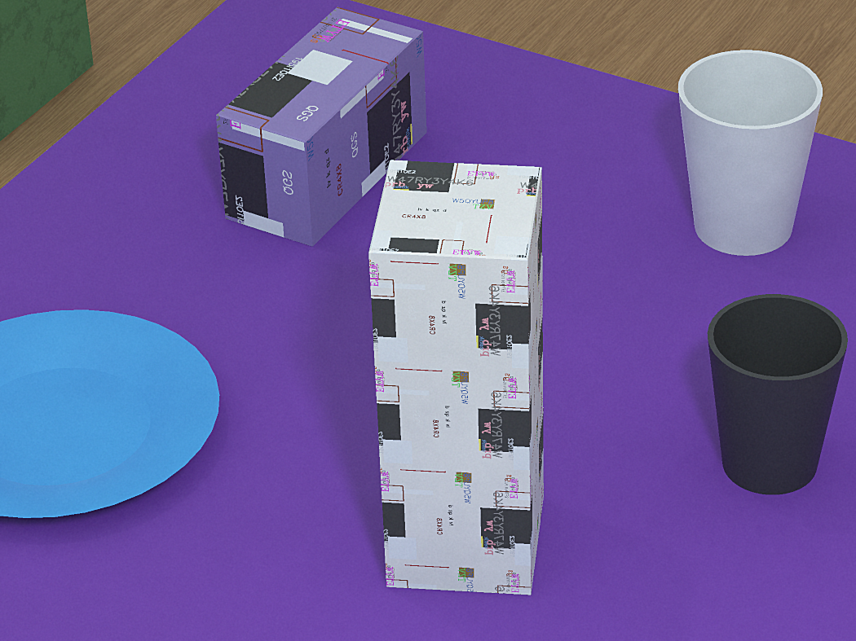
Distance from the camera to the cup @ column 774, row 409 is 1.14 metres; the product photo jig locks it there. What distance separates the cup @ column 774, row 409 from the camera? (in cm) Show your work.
Distance = 114.0 cm (your figure)
There's nothing to calculate: the depth is 114.0 cm.
